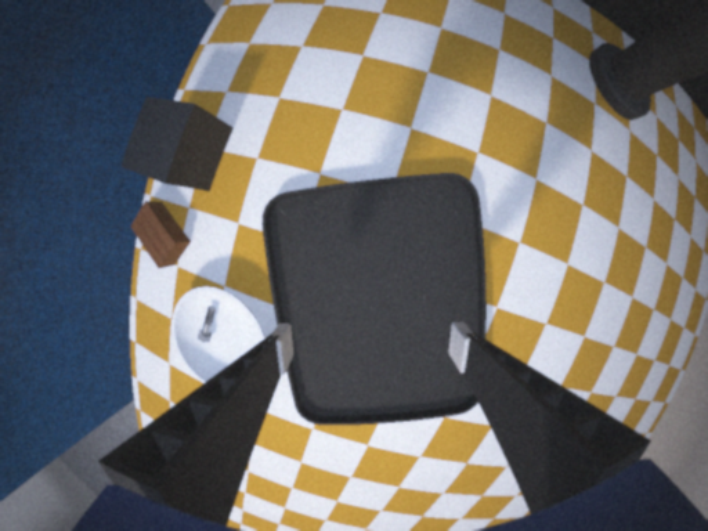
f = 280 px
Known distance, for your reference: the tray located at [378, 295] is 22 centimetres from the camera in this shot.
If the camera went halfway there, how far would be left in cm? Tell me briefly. That would be 11 cm.
